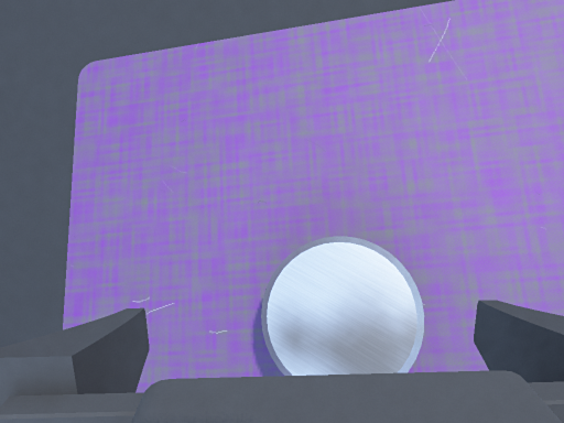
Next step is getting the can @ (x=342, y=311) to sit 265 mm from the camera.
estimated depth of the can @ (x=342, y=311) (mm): 223
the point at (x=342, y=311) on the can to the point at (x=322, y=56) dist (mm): 174
